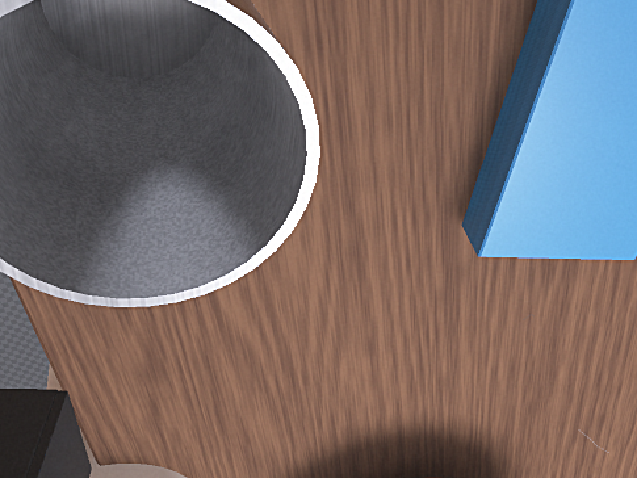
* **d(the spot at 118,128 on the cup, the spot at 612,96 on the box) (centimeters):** 17.2
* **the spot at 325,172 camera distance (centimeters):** 31.5
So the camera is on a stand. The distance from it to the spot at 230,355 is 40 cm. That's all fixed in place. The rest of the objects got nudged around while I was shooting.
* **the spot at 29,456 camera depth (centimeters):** 11.1
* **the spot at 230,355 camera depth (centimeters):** 40
